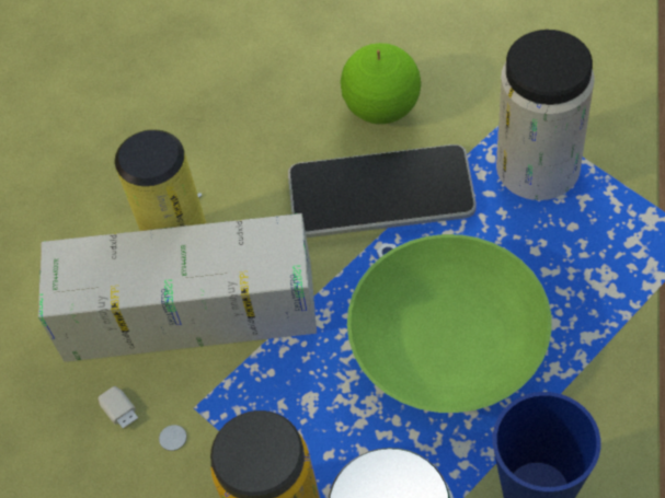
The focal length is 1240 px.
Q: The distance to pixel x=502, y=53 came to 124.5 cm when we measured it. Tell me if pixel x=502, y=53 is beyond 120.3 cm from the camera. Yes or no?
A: yes
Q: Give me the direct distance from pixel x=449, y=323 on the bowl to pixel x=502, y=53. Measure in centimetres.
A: 31.8 cm
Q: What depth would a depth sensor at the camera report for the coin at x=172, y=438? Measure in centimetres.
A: 104.3 cm
